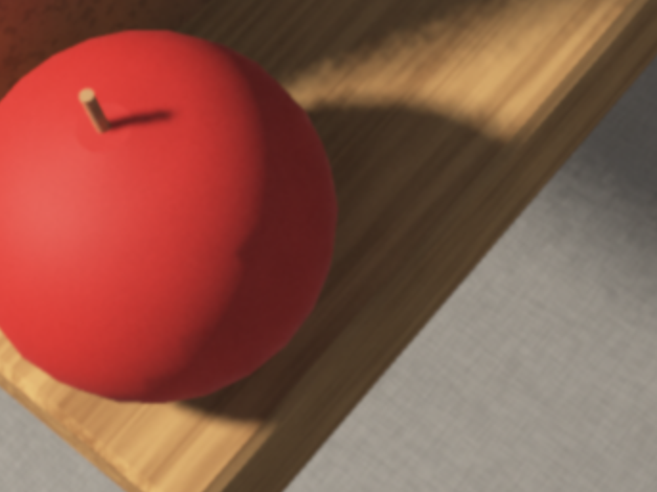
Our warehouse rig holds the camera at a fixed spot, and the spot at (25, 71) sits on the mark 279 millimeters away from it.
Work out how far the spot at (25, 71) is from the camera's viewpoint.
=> 279 millimeters
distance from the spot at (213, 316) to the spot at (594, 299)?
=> around 622 millimeters
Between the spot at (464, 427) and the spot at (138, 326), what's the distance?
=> around 599 millimeters
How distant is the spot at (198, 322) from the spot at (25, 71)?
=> around 67 millimeters
